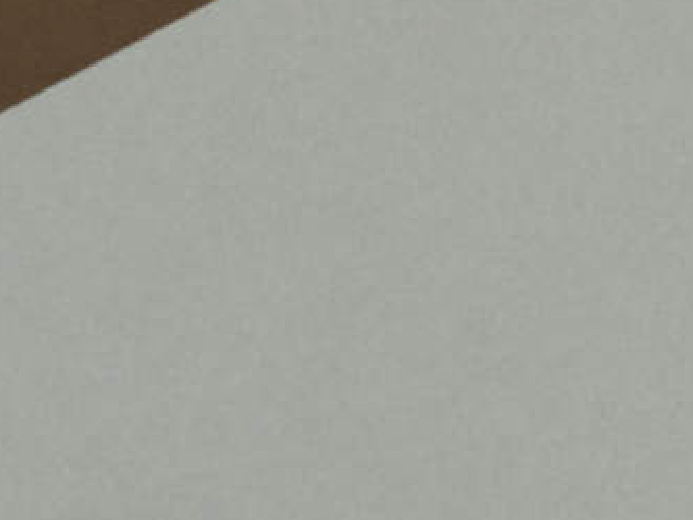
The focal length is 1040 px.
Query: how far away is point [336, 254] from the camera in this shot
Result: around 30.8 centimetres
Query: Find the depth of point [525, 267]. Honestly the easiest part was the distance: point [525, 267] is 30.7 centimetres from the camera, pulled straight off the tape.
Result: 30.7 centimetres
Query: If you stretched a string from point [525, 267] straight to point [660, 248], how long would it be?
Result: around 4.2 centimetres
